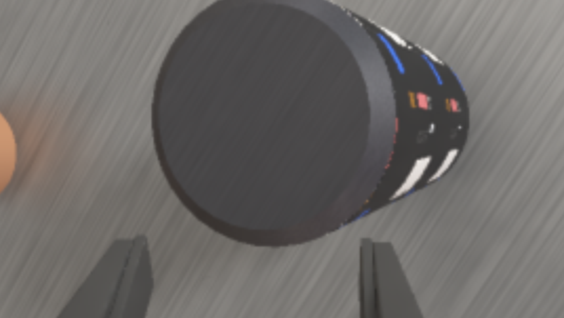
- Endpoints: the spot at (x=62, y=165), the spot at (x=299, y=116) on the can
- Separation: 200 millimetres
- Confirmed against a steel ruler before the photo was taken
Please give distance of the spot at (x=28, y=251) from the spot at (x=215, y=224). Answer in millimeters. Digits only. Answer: 199
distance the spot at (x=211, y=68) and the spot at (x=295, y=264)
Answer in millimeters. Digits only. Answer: 149
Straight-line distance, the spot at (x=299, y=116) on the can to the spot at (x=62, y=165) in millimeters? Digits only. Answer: 200
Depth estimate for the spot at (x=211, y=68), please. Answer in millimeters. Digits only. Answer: 153
